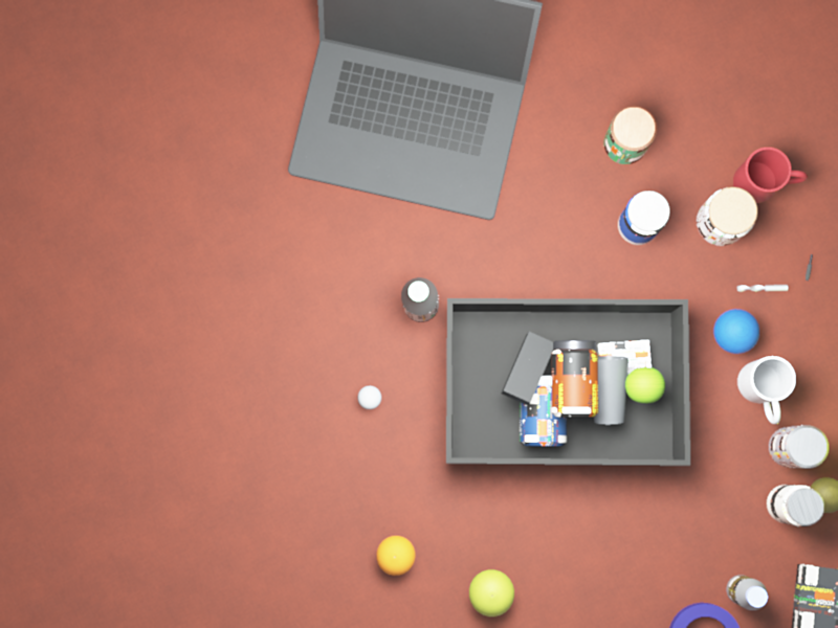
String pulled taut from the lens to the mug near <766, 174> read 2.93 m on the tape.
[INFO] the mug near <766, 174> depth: 2.93 m.
